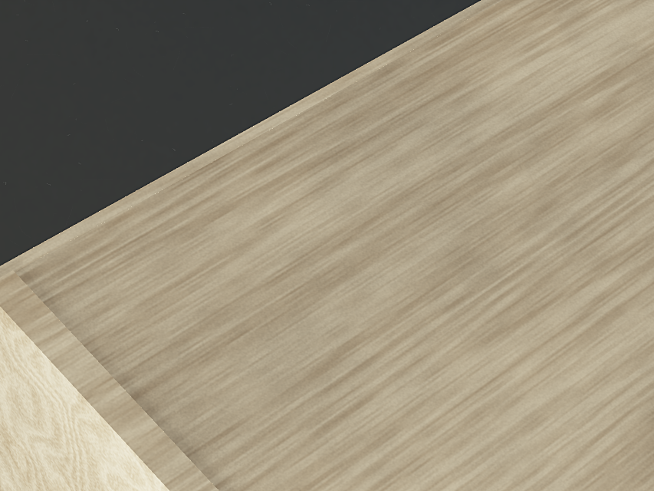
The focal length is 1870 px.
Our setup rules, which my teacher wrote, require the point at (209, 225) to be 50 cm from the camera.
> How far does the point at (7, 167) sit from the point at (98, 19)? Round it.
roughly 27 cm
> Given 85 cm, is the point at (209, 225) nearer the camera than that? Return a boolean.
true
